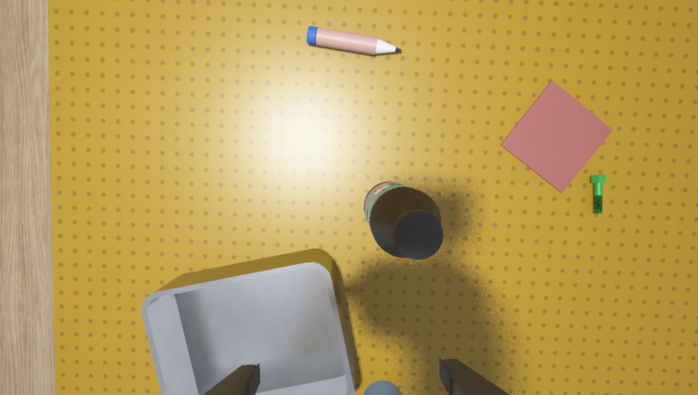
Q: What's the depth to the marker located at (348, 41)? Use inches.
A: 14.8
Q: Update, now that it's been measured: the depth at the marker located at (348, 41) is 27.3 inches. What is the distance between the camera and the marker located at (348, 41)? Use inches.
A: 27.3
